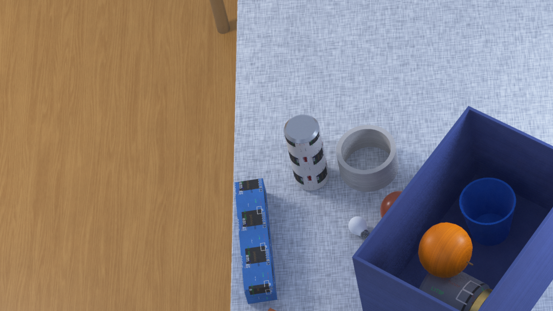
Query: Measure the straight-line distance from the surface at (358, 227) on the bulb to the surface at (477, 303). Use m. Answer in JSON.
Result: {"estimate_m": 0.26}
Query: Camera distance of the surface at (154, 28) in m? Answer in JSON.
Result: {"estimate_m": 4.13}
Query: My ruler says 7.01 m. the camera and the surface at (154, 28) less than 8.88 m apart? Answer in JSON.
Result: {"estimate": true}
